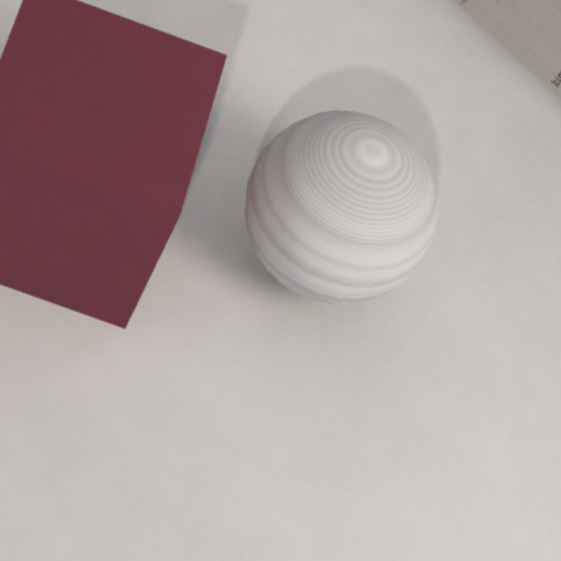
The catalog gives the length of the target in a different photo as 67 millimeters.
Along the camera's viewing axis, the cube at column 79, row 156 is 447 millimeters out.
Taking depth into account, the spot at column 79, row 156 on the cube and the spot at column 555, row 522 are 134 millimeters apart.
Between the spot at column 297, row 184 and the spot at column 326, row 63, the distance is 77 millimeters.
